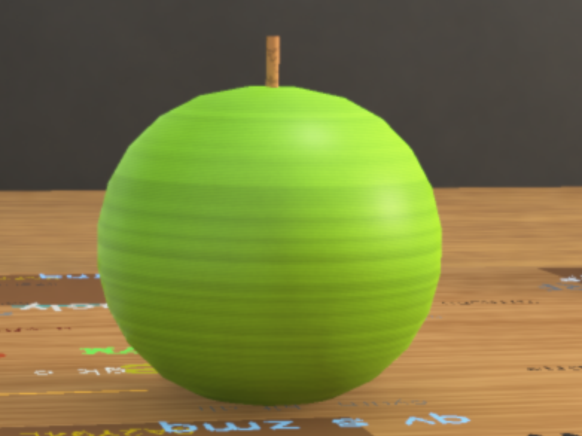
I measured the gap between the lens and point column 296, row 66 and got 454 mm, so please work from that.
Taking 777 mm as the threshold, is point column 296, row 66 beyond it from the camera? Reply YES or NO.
NO.
